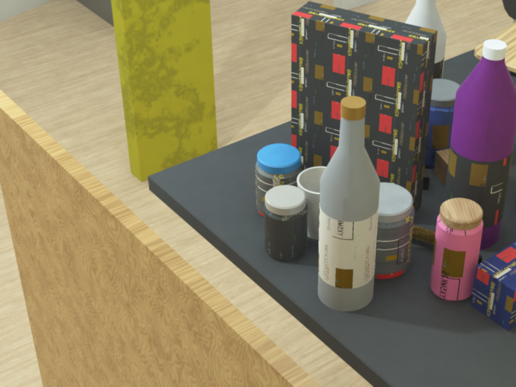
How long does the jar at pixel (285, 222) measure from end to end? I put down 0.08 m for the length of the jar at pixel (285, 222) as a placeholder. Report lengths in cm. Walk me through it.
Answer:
Distance from the camera: about 137.4 cm
Edges: (285, 185), (285, 259)
Apparent size = 259 - 185 = 74 px
Focal length: about 970 px
Real size = distance from the camera * apparent size / focal length = 137.4 * 74 / 970 = 10.5 cm
